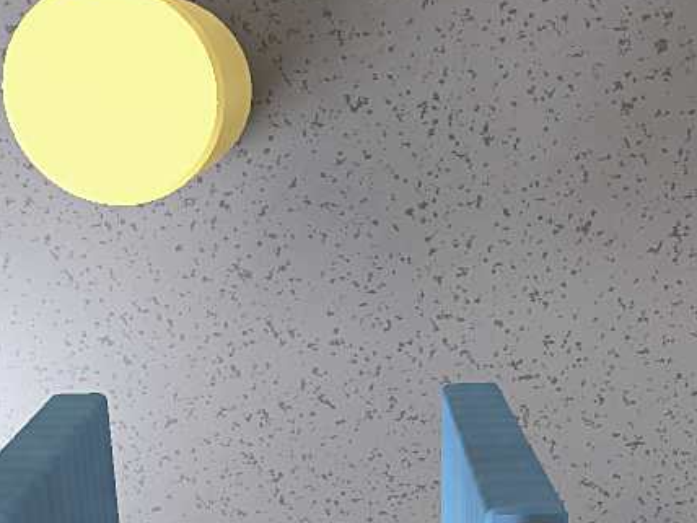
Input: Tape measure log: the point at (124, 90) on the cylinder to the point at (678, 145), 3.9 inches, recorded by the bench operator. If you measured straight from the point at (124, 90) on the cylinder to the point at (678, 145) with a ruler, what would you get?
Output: 3.9 inches
